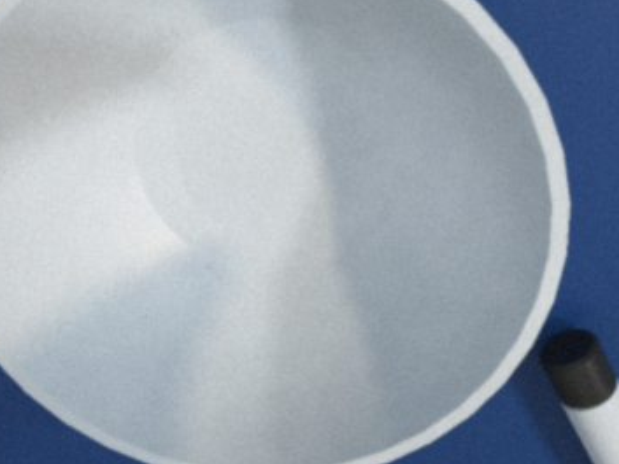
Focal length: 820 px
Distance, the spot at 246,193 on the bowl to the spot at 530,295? 2.8 in.
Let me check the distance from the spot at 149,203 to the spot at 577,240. 4.1 in.
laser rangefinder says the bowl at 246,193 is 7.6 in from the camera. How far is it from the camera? 7.6 in.
